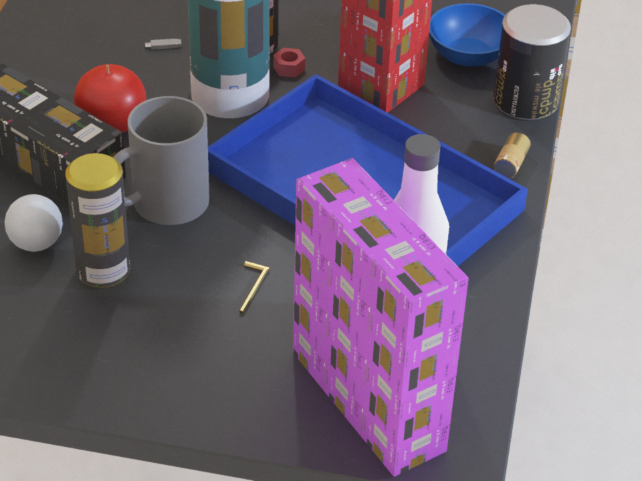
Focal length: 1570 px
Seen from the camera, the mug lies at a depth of 1.55m.
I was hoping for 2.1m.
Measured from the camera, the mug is 1.55m away.
